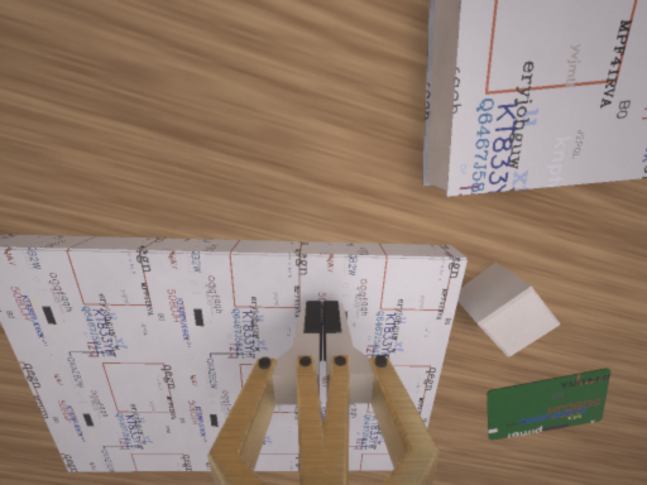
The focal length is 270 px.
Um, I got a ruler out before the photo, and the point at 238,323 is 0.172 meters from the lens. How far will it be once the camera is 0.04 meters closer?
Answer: 0.132 meters
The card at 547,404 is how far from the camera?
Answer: 0.232 meters
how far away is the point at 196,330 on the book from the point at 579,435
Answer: 0.342 meters
